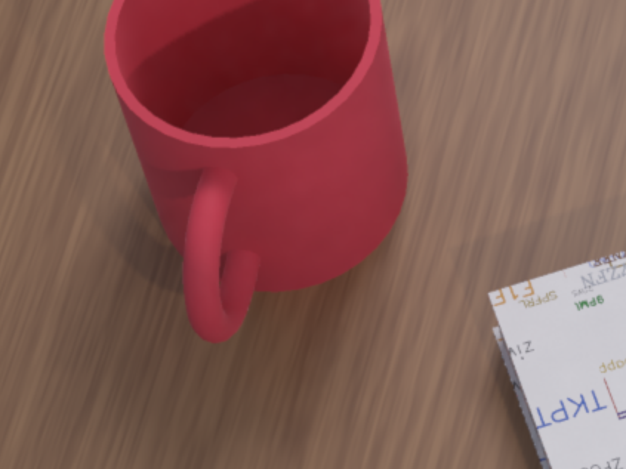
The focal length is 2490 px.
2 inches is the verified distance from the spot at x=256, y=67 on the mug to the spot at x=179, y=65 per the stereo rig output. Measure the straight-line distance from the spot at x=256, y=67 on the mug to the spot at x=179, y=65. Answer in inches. 2 inches.
